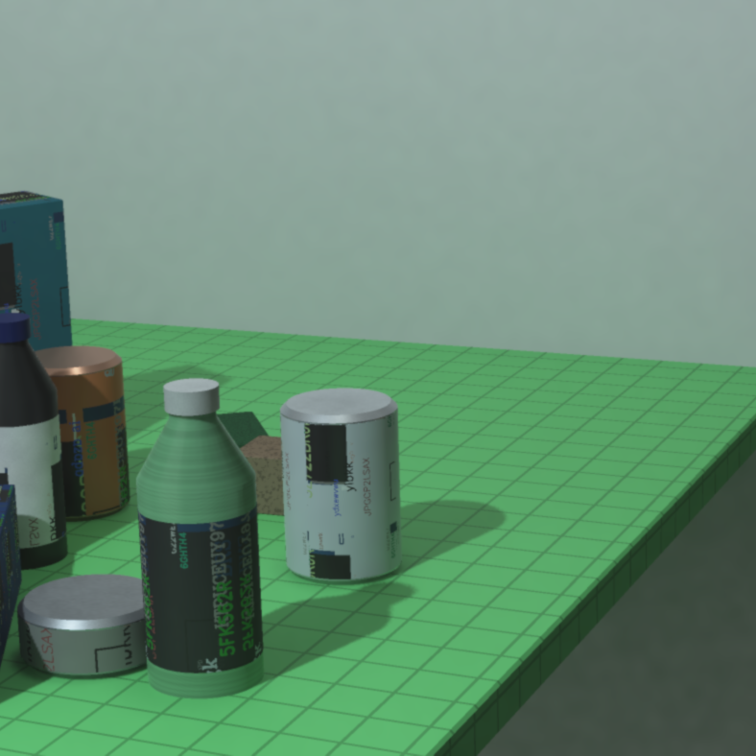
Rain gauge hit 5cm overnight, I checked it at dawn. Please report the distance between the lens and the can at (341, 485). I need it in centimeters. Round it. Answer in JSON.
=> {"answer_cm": 130}
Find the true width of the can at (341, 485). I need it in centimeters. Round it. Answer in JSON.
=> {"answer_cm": 7}
